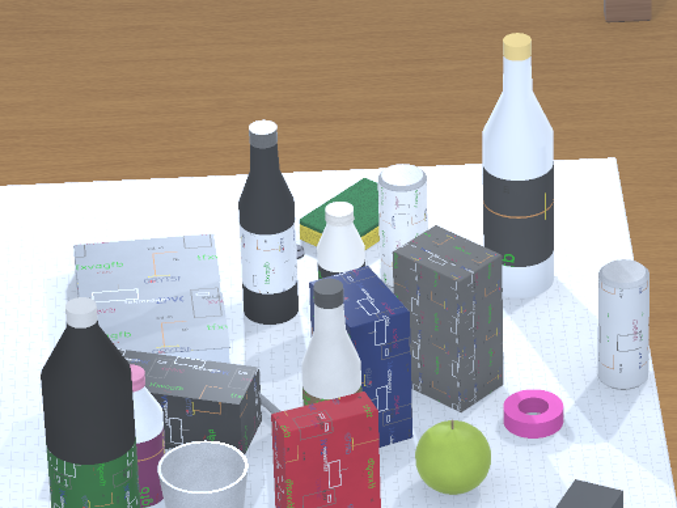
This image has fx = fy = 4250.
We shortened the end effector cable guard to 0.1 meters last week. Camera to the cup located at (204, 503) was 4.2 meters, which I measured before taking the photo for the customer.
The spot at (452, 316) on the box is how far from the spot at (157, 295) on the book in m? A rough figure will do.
0.4 meters.
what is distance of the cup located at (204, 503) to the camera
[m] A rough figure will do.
4.2 meters.
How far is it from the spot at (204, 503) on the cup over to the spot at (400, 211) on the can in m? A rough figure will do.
0.6 meters.
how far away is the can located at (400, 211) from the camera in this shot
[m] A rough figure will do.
4.6 meters.
